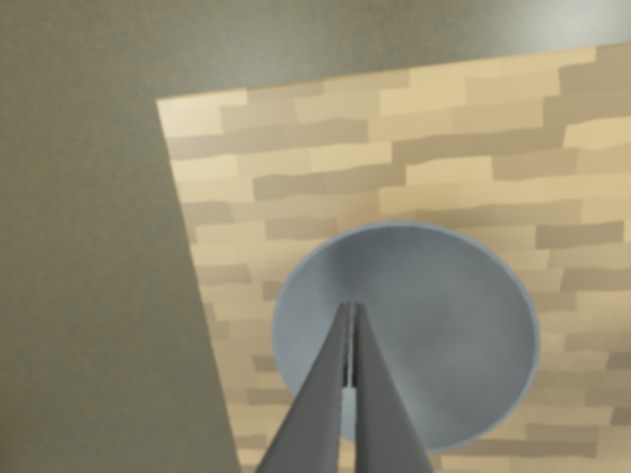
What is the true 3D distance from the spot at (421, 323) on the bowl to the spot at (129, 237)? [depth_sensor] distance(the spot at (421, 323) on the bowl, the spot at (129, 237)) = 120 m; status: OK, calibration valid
I think there's been a mix-up: it looks like 123 cm, not 120 m.
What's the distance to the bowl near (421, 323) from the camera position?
Roughly 30 cm
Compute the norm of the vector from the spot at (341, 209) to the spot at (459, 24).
Roughly 89 cm
